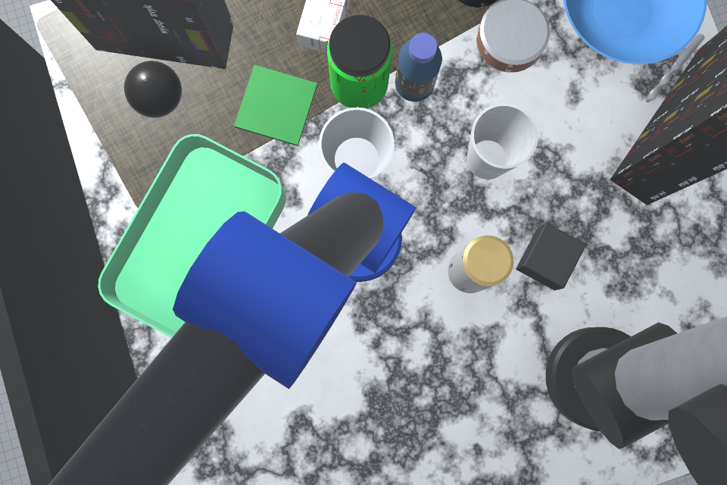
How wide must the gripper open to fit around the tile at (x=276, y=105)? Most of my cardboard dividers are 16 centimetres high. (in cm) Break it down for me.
Depth ~ 91.4 cm
Edges: (244, 95), (307, 115)
Span in the image = sqrt((307 - 244)**2 + (115 - 95)**2) = 66 px
Focal length ~ 740 px
Actual span = depth * span in the image / focal length = 91.4 * 66 / 740 = 8.2 cm
